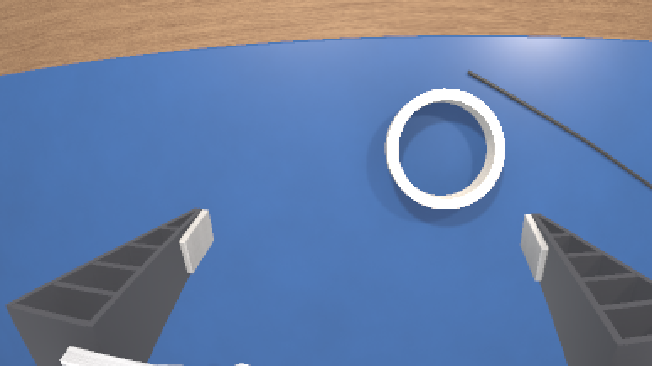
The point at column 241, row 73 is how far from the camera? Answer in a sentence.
The point at column 241, row 73 has a depth from the camera of 364 millimetres.

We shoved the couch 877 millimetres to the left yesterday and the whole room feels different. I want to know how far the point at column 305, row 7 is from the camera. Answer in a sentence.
The distance between the lens and the point at column 305, row 7 is 1227 millimetres.

